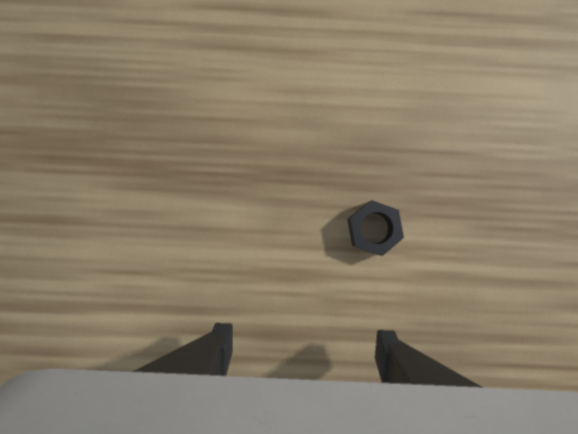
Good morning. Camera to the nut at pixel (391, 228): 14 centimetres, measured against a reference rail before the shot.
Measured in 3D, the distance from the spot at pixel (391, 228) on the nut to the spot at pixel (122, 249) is 8.8 centimetres.
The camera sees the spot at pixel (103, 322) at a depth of 14.5 centimetres.
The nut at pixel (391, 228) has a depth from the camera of 14 centimetres.
